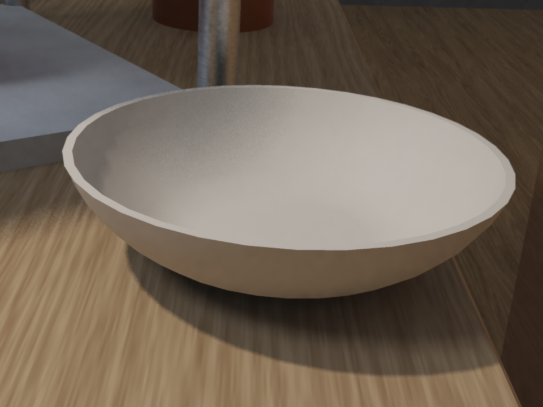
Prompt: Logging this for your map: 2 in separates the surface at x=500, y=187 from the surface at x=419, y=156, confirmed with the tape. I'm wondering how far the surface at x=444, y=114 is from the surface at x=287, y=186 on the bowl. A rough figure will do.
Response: 76 in

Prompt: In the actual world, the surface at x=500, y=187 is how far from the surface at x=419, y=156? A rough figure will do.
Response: 2 in

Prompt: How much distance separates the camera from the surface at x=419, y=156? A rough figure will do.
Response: 11 in

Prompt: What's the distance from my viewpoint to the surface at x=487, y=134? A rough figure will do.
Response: 80 in

